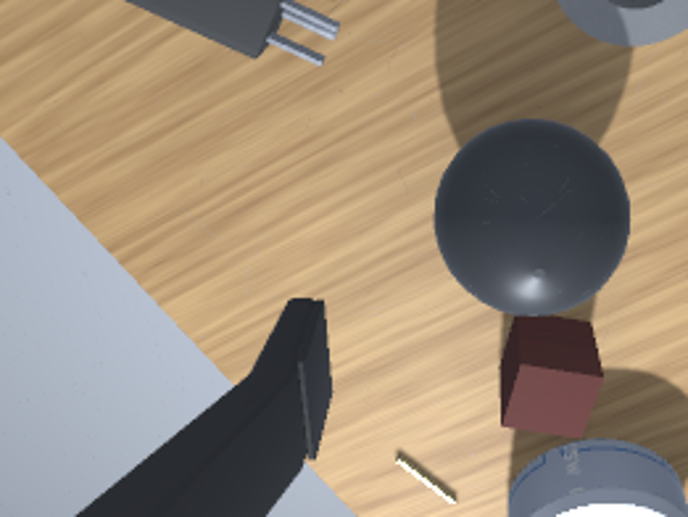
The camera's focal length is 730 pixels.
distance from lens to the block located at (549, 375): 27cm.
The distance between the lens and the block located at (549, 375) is 27cm.
